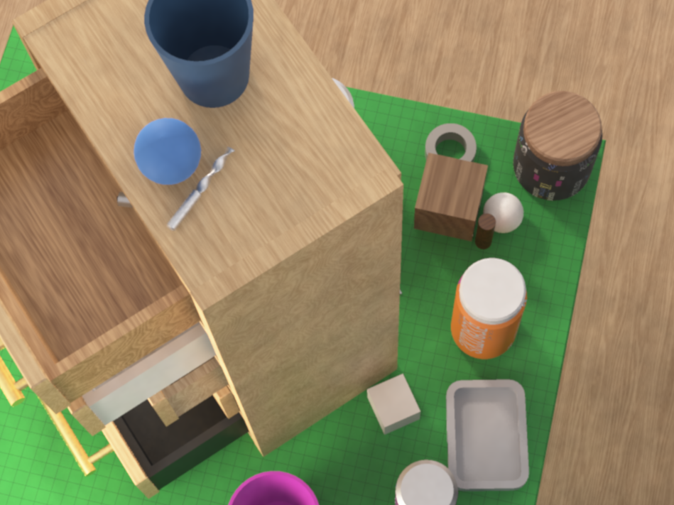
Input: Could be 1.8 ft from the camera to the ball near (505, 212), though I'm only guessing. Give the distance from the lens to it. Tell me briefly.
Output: Roughly 4.6 ft from the viewpoint.
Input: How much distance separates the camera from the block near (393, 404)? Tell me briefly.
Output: Somewhere near 4.4 ft.
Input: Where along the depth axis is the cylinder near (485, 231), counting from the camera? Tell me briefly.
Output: 4.5 ft.
